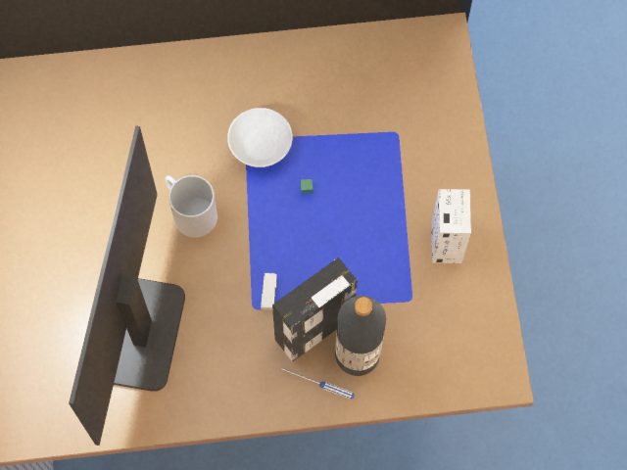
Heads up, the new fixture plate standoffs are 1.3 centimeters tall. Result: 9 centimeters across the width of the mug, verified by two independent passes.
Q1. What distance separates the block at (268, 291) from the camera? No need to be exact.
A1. 282 centimeters

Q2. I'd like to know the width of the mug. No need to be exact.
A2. 9 centimeters

